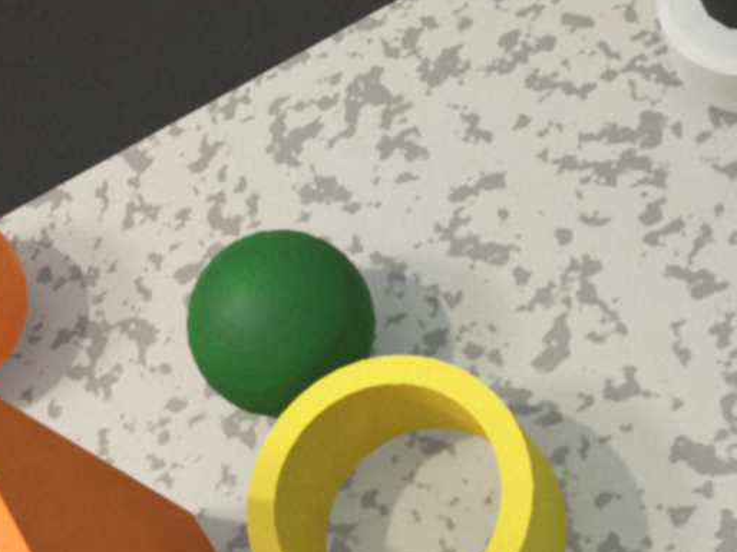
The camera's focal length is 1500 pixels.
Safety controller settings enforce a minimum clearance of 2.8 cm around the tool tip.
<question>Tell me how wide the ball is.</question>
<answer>about 6.3 cm</answer>
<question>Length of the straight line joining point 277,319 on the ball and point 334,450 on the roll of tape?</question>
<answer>about 5.4 cm</answer>
